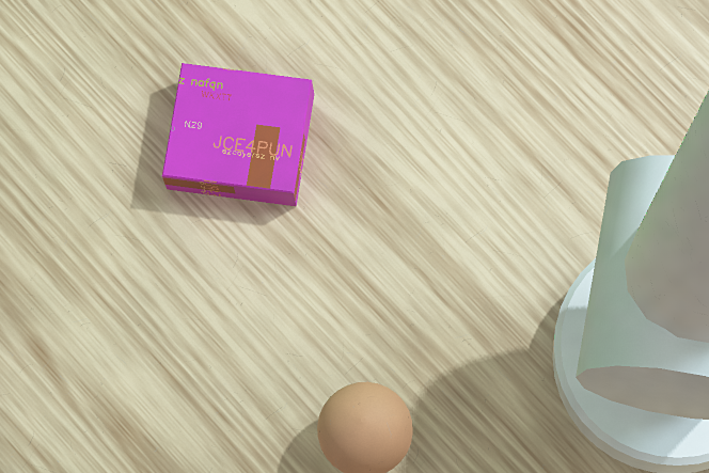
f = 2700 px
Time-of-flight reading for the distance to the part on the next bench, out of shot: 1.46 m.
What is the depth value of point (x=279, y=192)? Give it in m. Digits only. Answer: 1.65
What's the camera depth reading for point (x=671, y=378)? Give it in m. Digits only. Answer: 1.43
